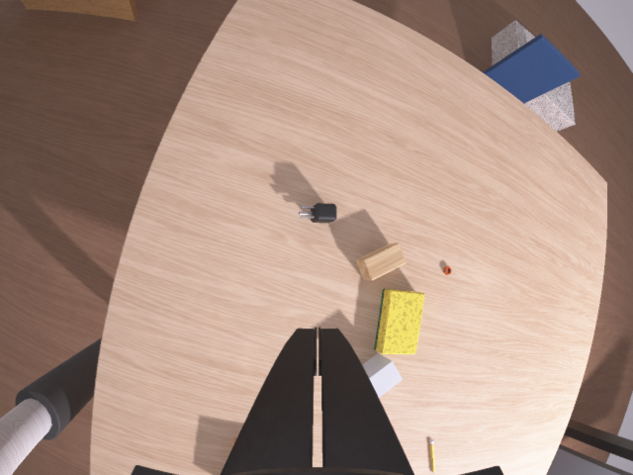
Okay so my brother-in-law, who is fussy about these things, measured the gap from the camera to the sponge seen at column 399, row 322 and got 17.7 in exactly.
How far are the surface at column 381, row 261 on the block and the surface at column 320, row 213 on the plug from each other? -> 4.4 in
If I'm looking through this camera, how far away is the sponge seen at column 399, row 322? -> 17.7 in
